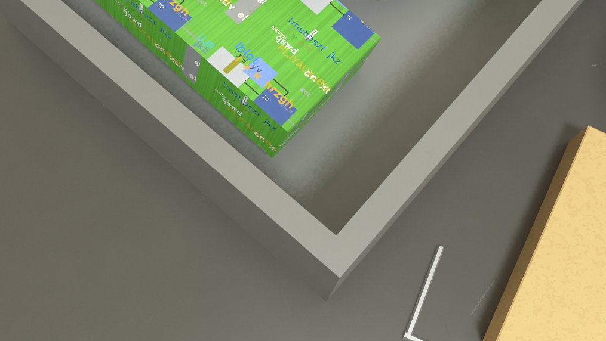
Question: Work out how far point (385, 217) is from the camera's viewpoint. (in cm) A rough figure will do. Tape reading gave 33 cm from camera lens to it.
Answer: Depth: 33 cm.

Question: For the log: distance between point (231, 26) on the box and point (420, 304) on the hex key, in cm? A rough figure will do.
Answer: It comes to 21 cm.

